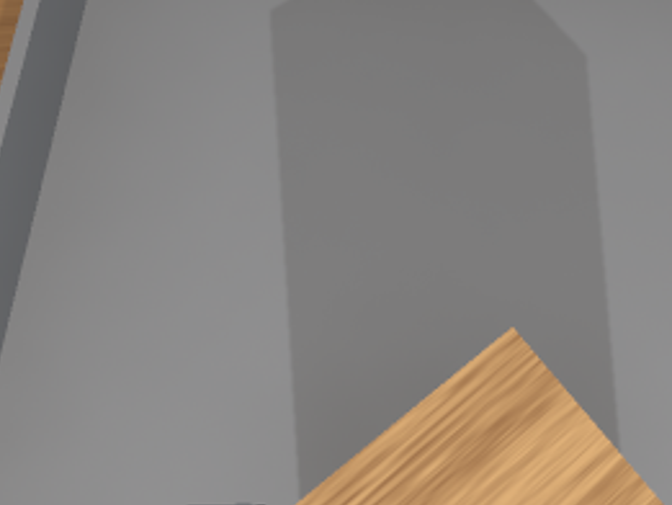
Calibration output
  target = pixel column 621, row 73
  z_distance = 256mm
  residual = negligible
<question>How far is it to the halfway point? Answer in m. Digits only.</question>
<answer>0.128</answer>
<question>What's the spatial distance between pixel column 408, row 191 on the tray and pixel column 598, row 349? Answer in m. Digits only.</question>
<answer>0.067</answer>
